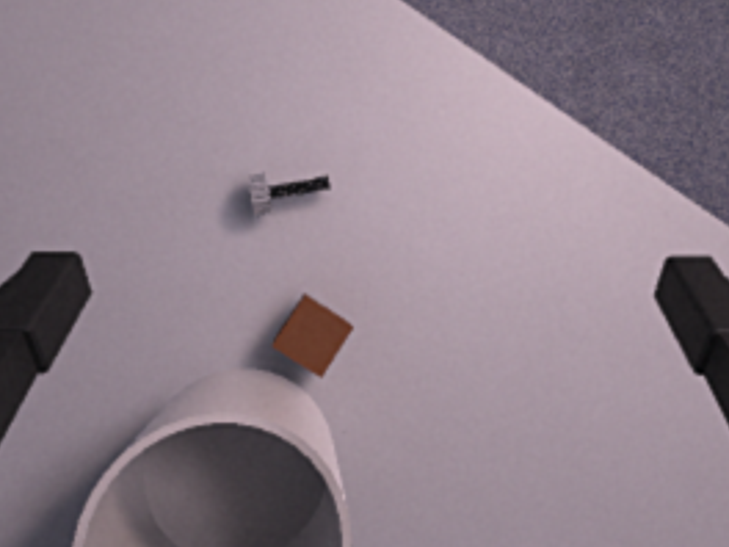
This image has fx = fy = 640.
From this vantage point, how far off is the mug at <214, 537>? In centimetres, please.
30.1
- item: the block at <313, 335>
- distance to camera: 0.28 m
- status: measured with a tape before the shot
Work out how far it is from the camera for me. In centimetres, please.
28
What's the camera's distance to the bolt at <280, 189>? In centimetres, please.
29
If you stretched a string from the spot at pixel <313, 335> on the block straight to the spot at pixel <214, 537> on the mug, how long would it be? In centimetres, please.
9.9
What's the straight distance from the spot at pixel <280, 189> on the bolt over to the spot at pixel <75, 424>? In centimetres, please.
13.4
